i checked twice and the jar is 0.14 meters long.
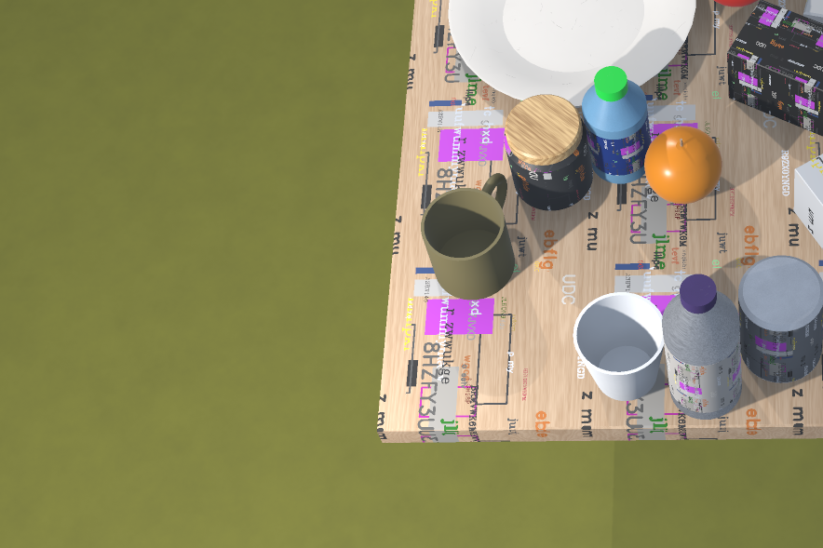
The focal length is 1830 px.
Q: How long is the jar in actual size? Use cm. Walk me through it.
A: Actual span = 14.0 cm (as stated)
There's nothing to calculate: the length is 14.0 cm.
